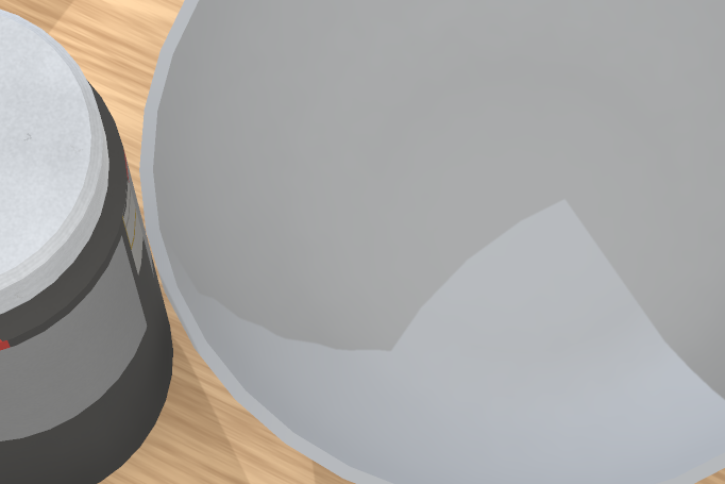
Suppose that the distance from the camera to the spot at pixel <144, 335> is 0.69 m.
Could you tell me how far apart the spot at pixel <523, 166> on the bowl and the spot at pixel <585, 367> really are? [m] 0.05 m
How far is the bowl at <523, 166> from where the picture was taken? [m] 0.75 m
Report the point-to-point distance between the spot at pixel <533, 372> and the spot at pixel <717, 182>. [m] 0.06 m
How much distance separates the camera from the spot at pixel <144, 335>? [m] 0.69 m
